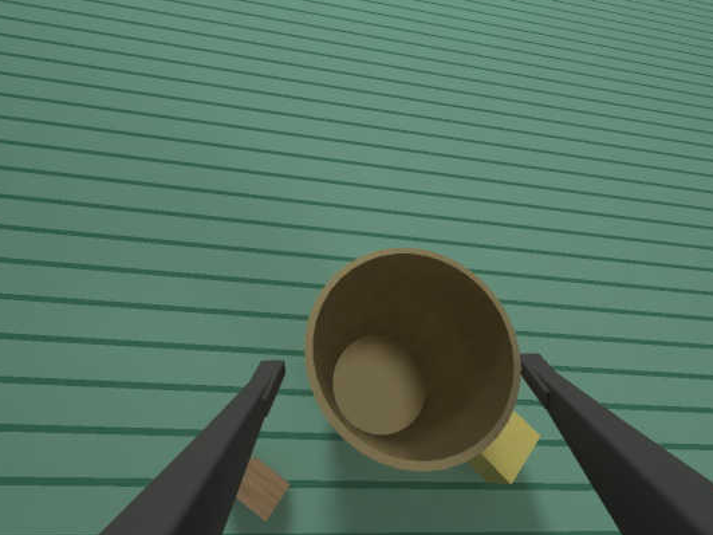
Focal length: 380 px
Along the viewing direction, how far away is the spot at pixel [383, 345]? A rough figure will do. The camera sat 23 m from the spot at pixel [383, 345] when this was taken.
Roughly 23 cm. The 23 m figure must have the wrong number or unit.
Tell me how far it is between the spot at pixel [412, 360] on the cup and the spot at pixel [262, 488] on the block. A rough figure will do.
It's about 10 cm.
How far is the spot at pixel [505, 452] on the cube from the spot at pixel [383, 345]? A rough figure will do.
Looks like 8 cm.
